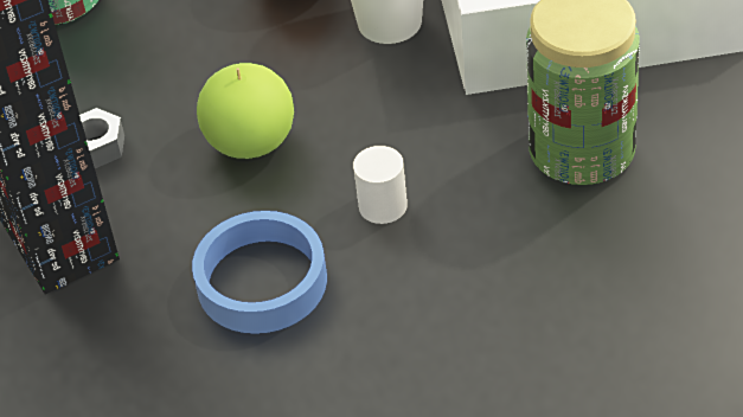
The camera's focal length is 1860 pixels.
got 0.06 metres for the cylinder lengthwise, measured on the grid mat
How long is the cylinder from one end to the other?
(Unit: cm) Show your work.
Physical size = 6.0 cm (given)
So the length is 6.0 cm.
